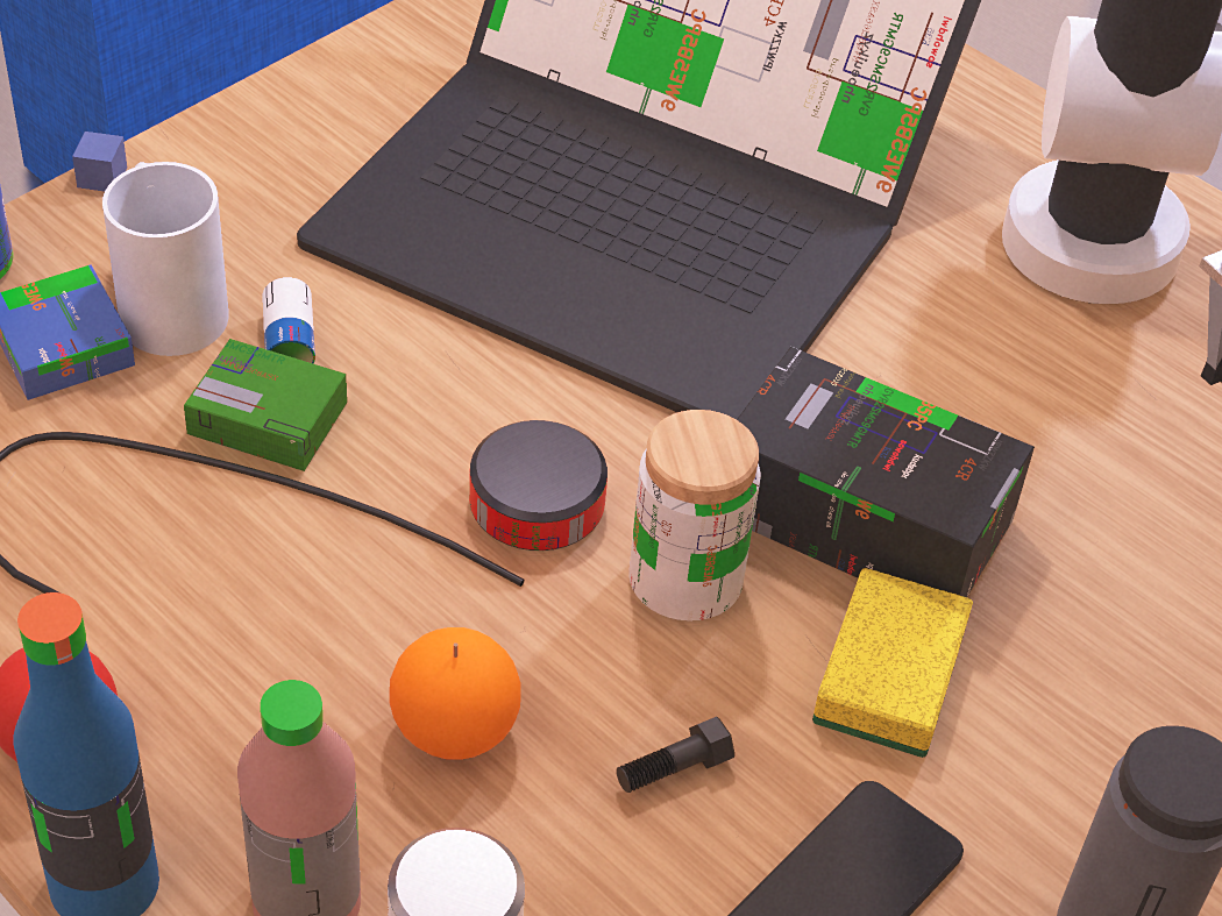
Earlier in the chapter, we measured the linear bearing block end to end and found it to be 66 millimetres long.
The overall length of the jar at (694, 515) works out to 130 millimetres.
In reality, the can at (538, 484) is 84 millimetres wide.
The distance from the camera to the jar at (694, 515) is 1241 millimetres.
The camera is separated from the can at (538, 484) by 1345 millimetres.
